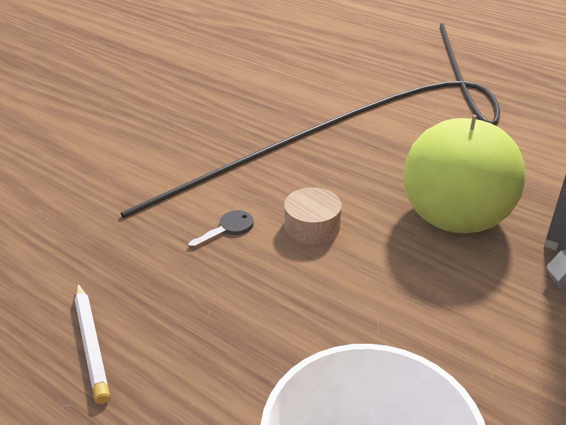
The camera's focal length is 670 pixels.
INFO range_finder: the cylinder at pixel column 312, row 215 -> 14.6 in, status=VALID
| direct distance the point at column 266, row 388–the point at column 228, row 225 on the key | 4.5 in |
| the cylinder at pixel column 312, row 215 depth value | 14.6 in |
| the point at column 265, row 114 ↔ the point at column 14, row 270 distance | 8.3 in |
